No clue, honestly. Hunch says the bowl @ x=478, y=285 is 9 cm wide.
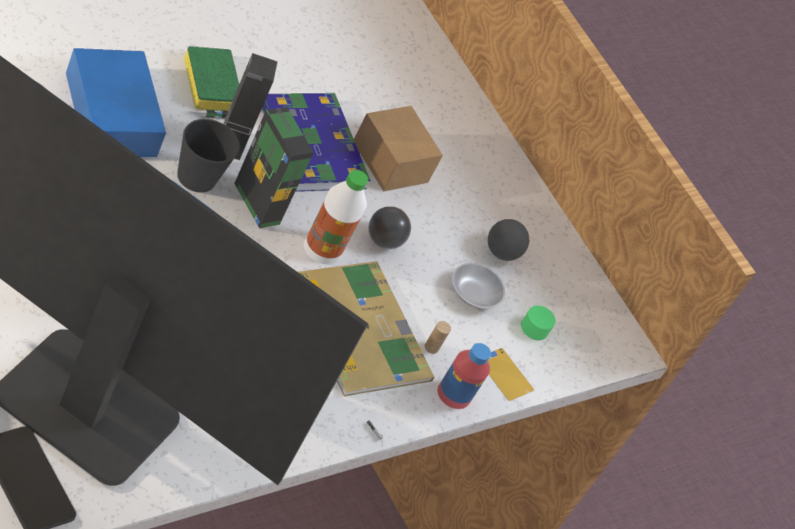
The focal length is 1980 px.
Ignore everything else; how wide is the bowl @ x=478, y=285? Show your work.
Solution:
Depth ~ 308.7 cm
Endpoints: (458, 266), (497, 305)
Apparent span = sqrt((497 - 458)**2 + (305 - 266)**2) = 55 px
Real span = depth * apparent span / focal length = 308.7 * 55 / 1980 = 8.6 cm
